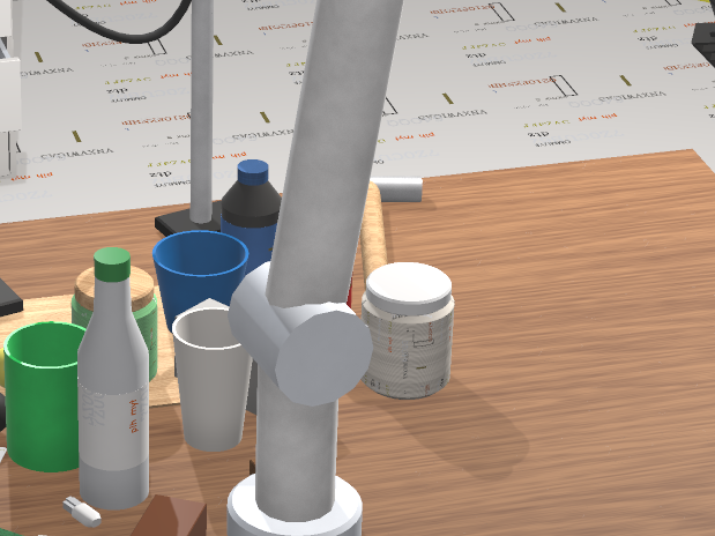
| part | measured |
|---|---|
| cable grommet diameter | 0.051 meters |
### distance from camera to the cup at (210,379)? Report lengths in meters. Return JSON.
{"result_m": 2.44}

